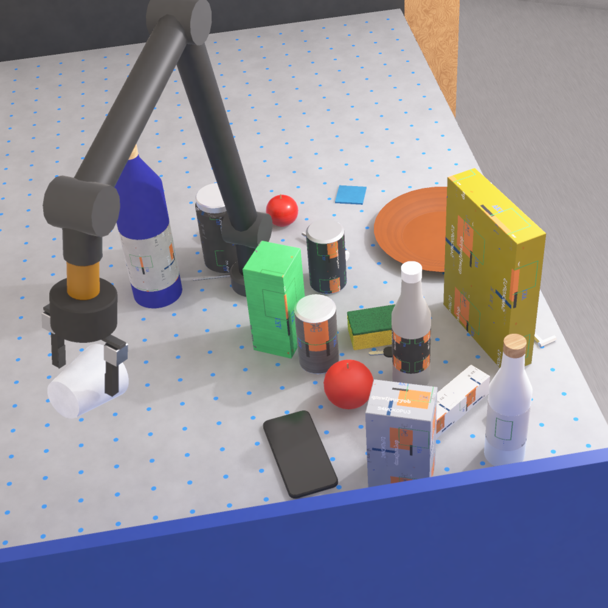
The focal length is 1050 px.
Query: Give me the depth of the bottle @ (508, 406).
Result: approximately 4.8 feet
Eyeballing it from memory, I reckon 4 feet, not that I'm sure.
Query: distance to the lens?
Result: approximately 4.8 feet
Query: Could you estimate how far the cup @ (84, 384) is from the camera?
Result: approximately 4.5 feet
